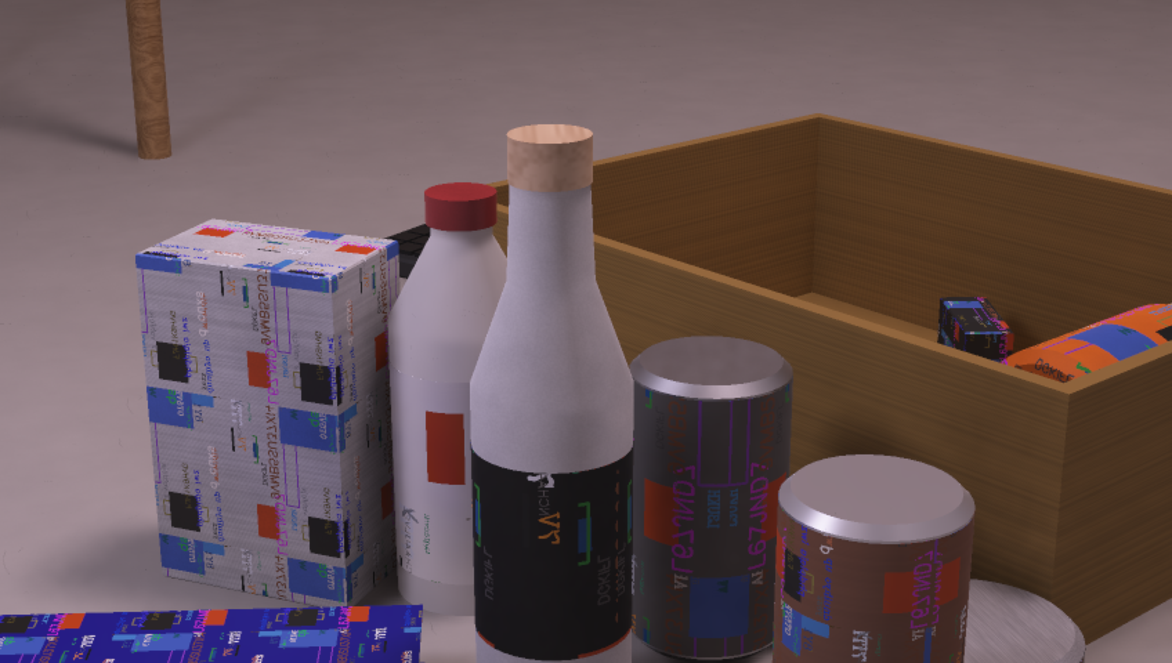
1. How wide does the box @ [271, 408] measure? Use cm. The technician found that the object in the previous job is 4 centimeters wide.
roughly 10.5 centimeters
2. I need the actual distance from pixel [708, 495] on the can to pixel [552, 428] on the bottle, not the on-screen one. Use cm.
10.4 centimeters or so.
